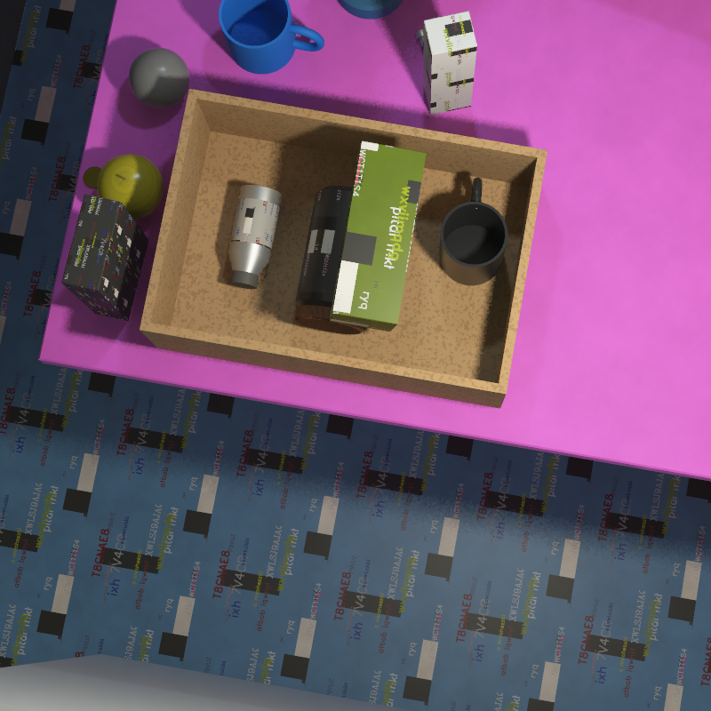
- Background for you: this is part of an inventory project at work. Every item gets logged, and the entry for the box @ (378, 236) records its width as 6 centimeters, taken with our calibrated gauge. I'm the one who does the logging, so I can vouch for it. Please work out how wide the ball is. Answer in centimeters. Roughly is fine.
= 6
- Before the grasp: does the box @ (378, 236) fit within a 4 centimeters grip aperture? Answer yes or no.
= no
